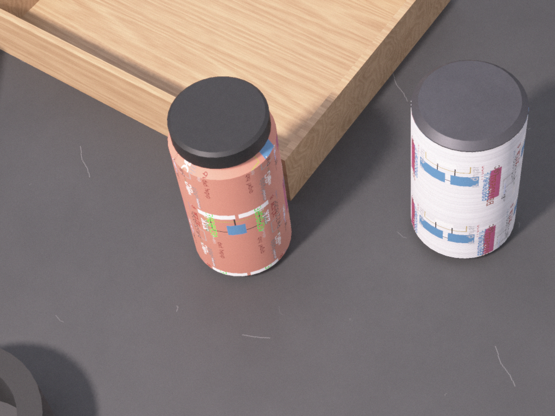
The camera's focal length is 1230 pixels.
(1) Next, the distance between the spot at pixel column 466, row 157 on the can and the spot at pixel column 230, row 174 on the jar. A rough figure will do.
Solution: 0.13 meters.
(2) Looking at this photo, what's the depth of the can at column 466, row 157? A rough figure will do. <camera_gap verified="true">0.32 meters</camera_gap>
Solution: 0.32 meters.
